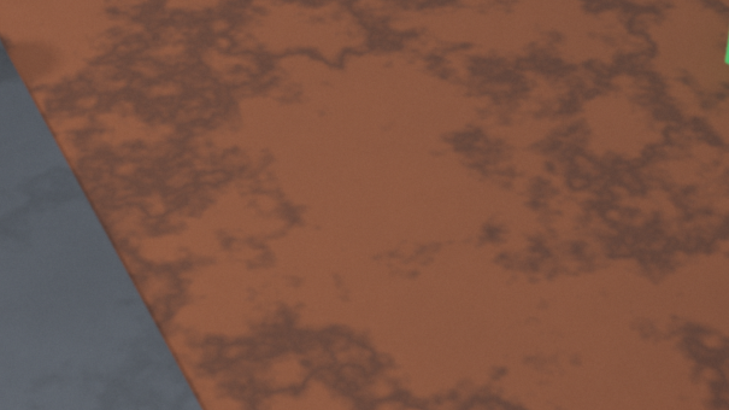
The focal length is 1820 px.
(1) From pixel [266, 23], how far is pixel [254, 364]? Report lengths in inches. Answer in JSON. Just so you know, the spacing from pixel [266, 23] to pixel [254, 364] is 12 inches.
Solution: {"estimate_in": 12}
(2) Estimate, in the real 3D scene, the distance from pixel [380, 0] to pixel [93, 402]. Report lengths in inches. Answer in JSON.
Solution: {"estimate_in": 15.2}
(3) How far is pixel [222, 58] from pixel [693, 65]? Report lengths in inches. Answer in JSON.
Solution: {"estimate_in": 11.1}
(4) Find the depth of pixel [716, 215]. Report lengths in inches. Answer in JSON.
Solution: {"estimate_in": 38.5}
